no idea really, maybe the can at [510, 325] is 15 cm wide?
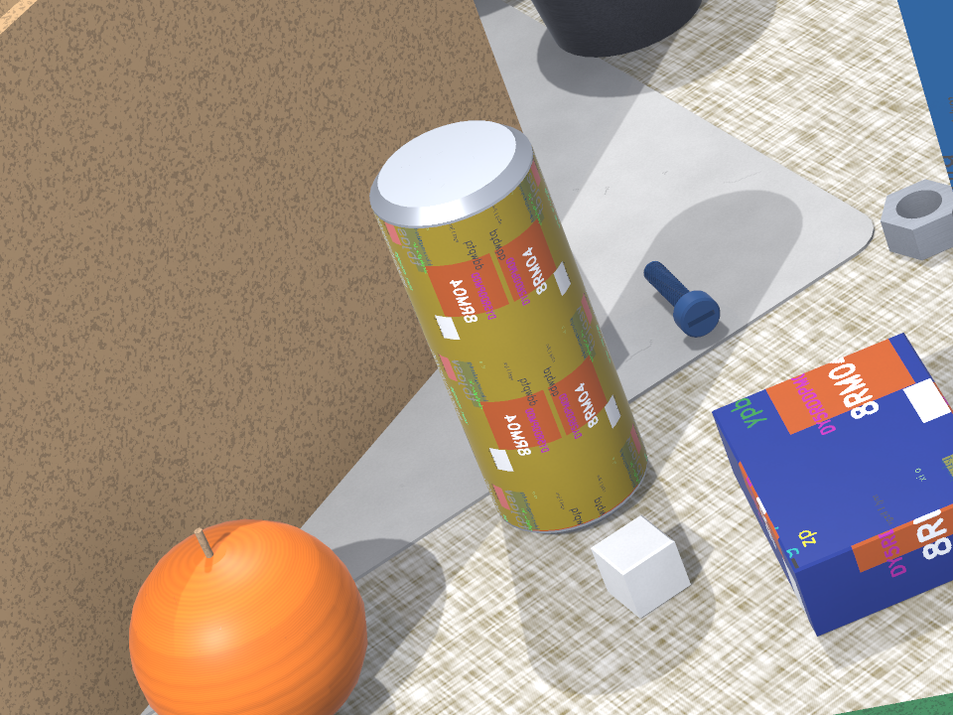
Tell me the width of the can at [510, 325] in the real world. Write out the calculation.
Distance ≈ 106.4 cm
Endpoints: (435, 359), (588, 295)
Apparent size = √((588 - 435)² + (359 - 295)²) = 166 px
Focal length ≈ 3380 px
Real size = distance · apparent size / focal length = 106.4 · 166 / 3380 = 5.2 cm
